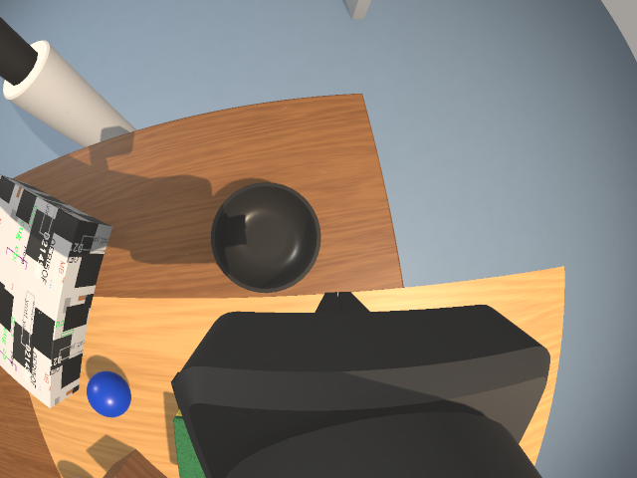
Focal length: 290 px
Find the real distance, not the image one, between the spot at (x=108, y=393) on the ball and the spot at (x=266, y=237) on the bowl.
Estimated: 0.19 m.

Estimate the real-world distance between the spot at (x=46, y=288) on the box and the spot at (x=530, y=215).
I'd say 1.449 m.

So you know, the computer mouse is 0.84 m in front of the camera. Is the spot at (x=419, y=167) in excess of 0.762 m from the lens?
Yes.

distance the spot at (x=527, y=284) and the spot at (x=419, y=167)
approx 0.798 m

